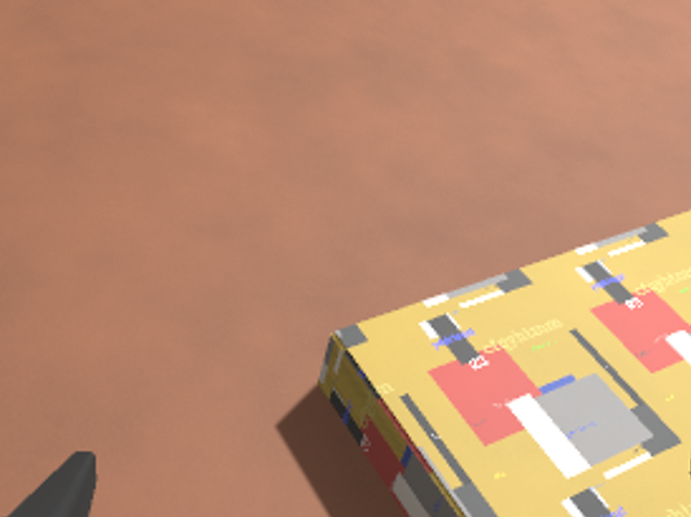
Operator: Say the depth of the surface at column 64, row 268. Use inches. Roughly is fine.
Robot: About 11 inches
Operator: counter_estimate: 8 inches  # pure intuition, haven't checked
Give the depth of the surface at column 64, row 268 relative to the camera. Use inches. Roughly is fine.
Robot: About 11 inches
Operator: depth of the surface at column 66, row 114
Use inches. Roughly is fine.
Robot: About 13 inches
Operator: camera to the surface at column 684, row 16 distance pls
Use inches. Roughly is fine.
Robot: About 18 inches
